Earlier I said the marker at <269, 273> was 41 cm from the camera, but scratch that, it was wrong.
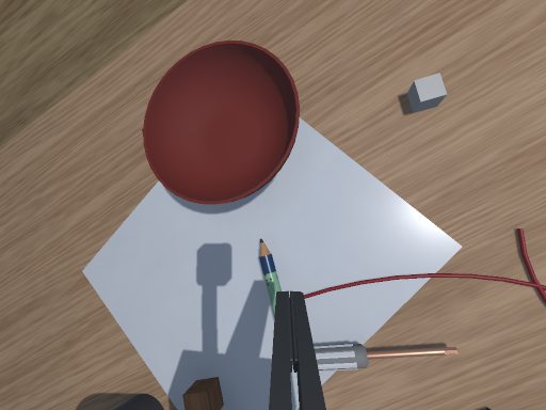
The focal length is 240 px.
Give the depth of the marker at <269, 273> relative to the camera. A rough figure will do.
The marker at <269, 273> sits 24 cm from the camera.

